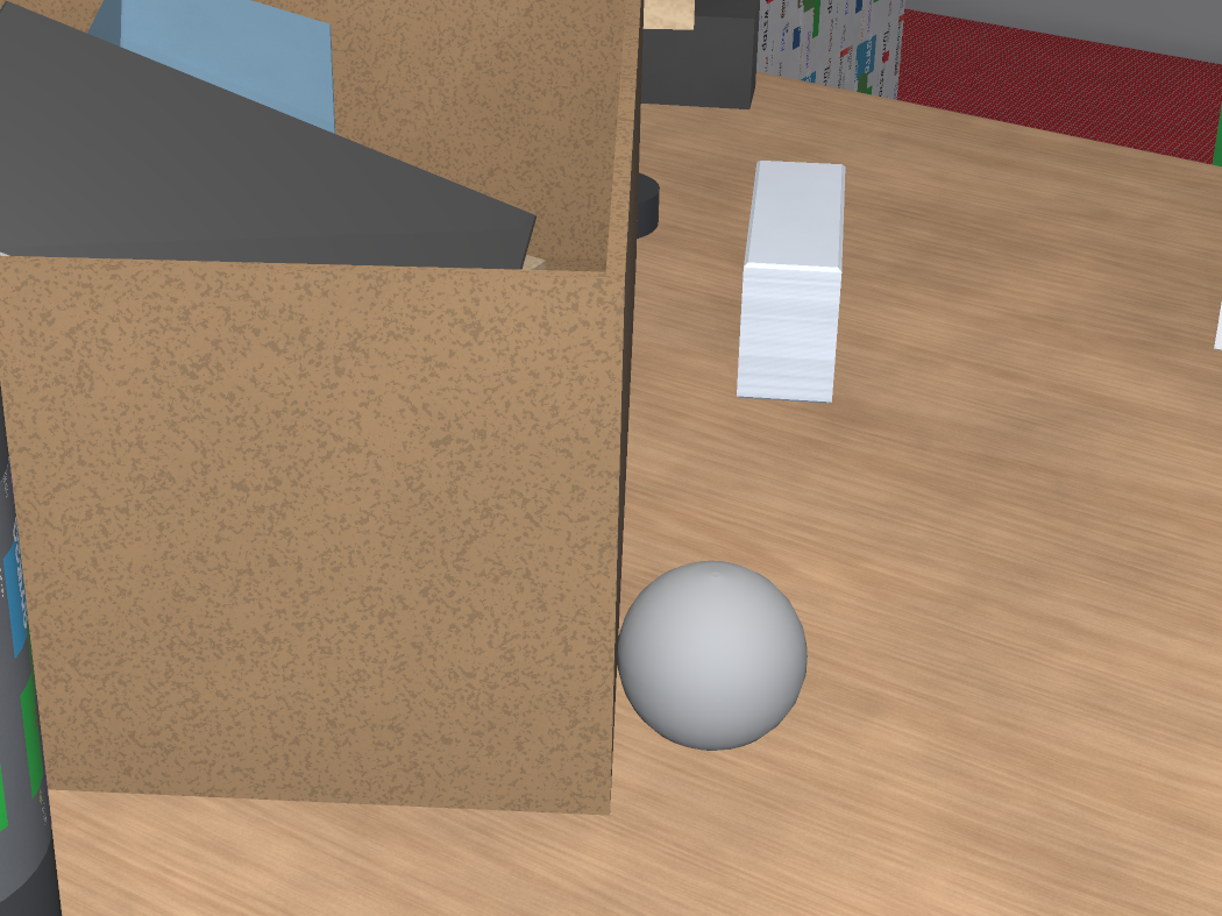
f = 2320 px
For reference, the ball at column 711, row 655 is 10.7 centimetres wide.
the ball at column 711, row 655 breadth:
10.7 centimetres
